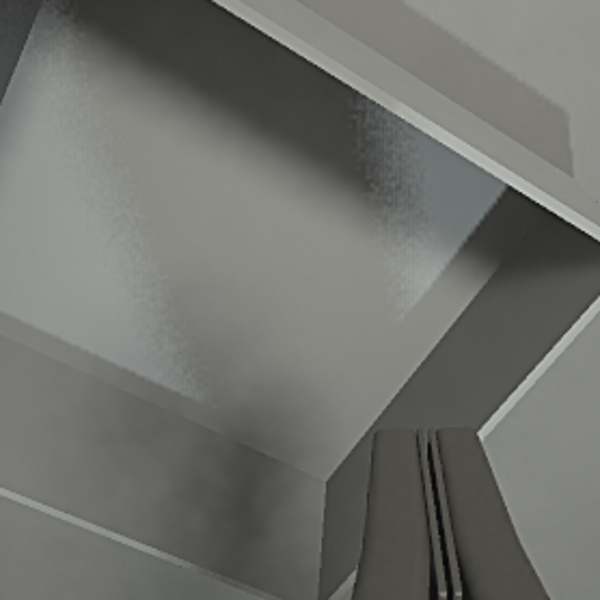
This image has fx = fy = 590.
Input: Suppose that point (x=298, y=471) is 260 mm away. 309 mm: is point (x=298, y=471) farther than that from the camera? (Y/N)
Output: N.
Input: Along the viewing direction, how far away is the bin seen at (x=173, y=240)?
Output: Approx. 209 mm.
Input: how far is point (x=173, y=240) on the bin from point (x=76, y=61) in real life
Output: Approx. 65 mm.
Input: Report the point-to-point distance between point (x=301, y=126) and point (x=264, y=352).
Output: Approx. 89 mm.
